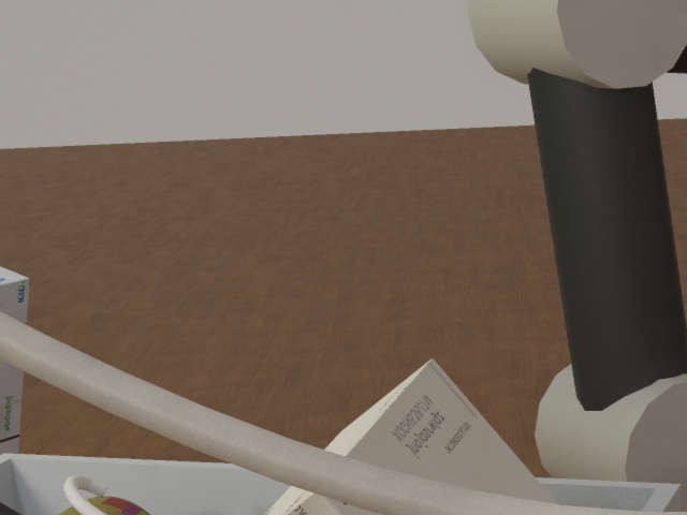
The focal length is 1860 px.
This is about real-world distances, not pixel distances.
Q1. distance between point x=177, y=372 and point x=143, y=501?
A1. It comes to 1085 millimeters.

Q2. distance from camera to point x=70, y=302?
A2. Looks like 2678 millimeters.

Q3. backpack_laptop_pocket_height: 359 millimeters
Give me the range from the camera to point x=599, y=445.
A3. Estimated at 1276 millimeters.

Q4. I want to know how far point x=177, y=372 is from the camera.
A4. 2144 millimeters.

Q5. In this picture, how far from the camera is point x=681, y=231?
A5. Looks like 3083 millimeters.

